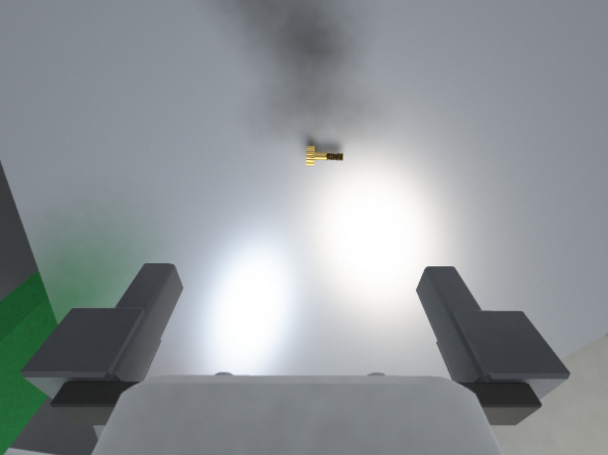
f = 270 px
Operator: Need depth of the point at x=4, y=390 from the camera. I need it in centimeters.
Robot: 88.1
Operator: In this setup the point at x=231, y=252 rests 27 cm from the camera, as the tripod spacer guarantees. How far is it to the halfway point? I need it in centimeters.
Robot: 13.5
